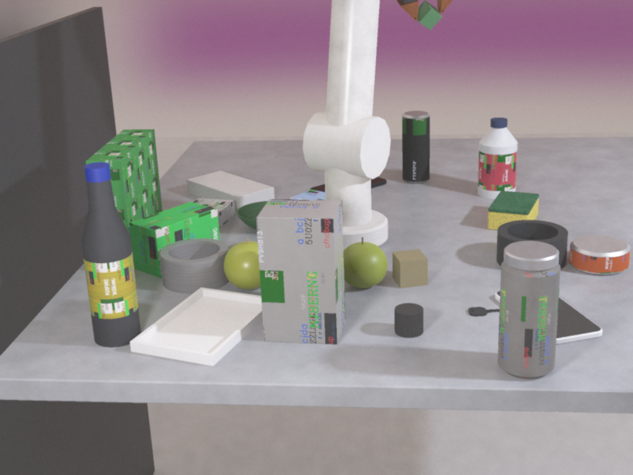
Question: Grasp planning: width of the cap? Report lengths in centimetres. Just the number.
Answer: 3.6

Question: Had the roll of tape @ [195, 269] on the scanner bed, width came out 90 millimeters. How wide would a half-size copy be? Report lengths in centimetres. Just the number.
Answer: 4.5

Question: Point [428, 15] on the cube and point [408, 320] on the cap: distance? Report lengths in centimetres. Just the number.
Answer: 66.1

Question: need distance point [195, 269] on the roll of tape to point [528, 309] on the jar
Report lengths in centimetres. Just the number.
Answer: 49.9

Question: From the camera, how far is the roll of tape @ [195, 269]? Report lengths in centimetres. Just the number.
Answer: 129.8

